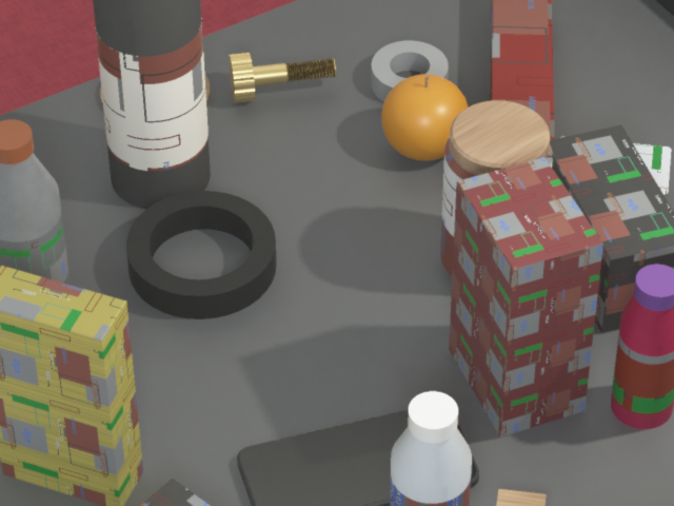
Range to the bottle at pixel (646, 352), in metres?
The camera is 1.51 m from the bottle at pixel (646, 352).
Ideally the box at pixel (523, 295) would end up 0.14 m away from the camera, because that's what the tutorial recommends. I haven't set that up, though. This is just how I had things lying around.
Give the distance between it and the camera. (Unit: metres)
That's 1.47 m.
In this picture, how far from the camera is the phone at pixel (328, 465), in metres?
About 1.53 m.
